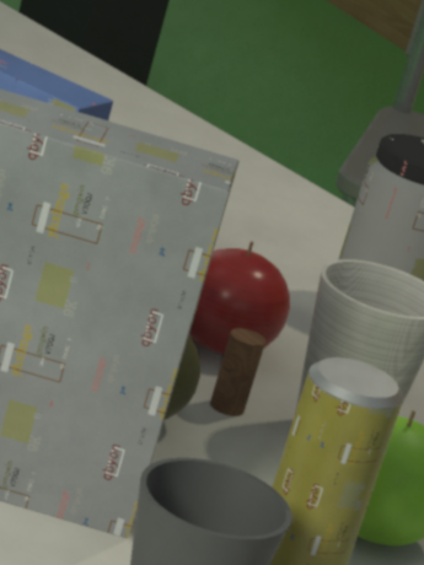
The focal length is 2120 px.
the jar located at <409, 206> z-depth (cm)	152.3
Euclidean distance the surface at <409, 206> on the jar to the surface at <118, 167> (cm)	45.2
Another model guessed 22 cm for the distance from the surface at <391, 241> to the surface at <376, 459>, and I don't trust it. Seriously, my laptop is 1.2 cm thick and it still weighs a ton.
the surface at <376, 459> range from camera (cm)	113.9
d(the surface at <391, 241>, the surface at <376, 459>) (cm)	41.6
